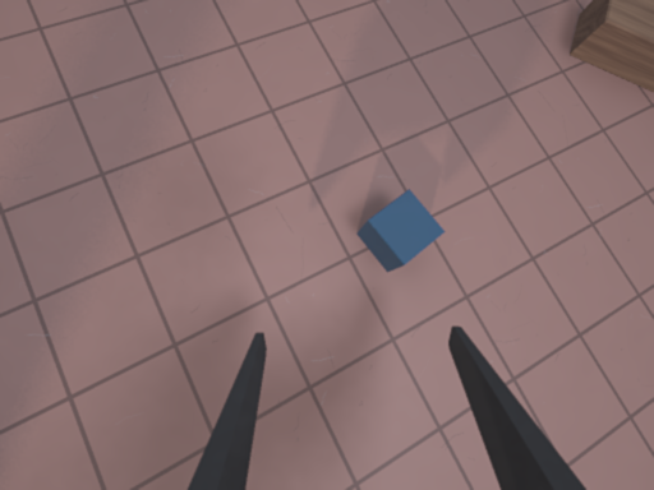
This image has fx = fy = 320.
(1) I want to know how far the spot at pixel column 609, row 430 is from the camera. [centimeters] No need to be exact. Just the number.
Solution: 18
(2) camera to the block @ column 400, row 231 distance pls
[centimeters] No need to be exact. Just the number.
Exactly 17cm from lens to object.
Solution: 17
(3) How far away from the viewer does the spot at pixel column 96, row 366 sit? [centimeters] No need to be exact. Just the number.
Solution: 17
